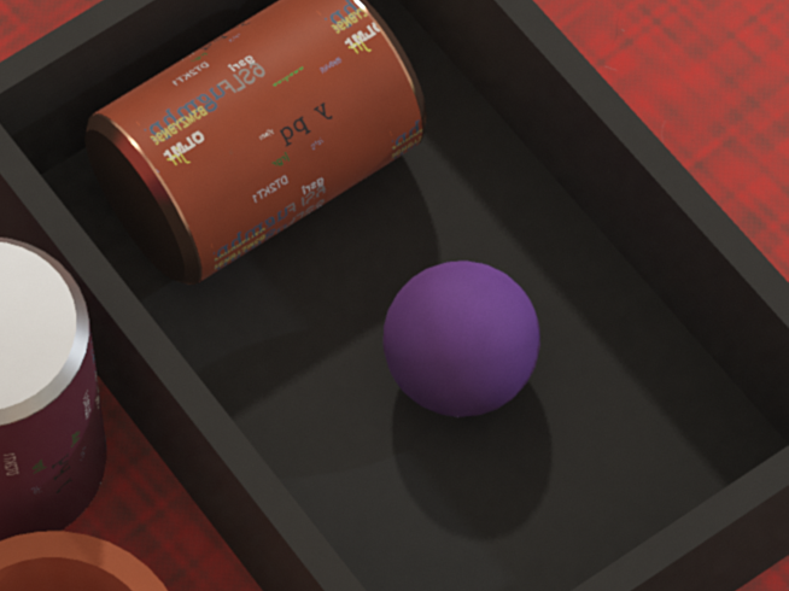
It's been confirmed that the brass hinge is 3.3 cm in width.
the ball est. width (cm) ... 6
